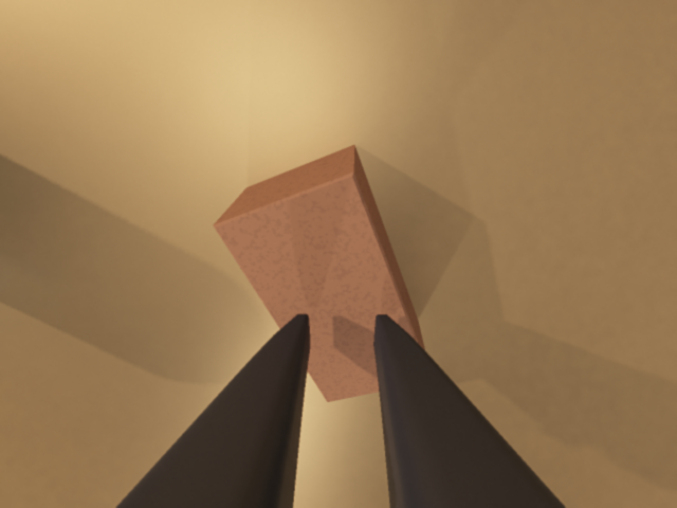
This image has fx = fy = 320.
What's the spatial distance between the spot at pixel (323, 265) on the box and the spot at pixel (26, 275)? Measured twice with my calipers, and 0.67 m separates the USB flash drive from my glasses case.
A string stretched from the spot at pixel (323, 265) on the box to the spot at pixel (26, 275) would measure 0.169 m.
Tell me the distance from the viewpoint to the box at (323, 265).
Seen from the camera, the box at (323, 265) lies at a depth of 0.11 m.
